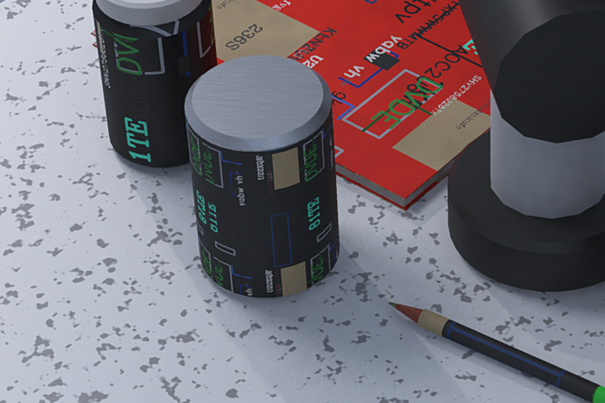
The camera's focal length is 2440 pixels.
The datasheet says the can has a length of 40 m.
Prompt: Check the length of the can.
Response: About 0.13 m, going by the photo. Is 40 m a typo?

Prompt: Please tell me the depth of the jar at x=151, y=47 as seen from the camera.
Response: 1.29 m.

